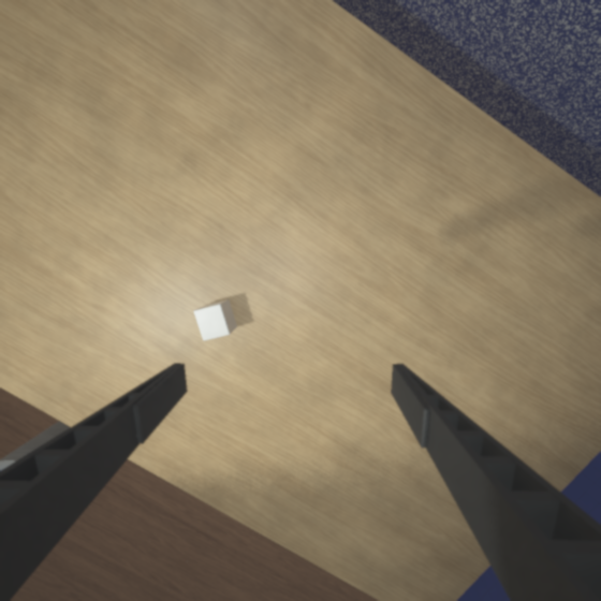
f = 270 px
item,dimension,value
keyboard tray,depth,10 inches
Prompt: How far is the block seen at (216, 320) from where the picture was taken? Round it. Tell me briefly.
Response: Close to 12 inches.

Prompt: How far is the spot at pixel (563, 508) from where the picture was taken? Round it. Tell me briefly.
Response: 2 inches, roughly.

